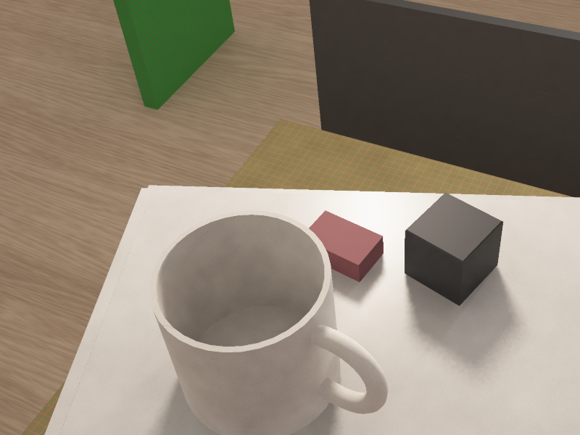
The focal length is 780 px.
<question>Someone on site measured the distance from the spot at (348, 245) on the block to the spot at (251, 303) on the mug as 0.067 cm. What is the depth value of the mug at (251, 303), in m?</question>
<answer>0.45 meters, roughly.</answer>
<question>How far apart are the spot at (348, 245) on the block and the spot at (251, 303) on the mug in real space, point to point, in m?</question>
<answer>Roughly 0.067 meters. The 0.067 cm figure must have the wrong number or unit.</answer>
